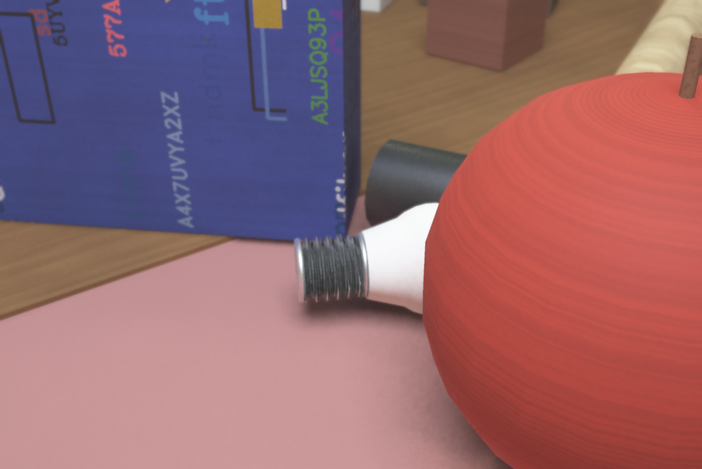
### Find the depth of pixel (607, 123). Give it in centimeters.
13.4

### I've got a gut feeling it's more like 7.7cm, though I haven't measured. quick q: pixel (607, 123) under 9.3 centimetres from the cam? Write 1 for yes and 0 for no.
0

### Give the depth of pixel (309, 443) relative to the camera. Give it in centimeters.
17.8

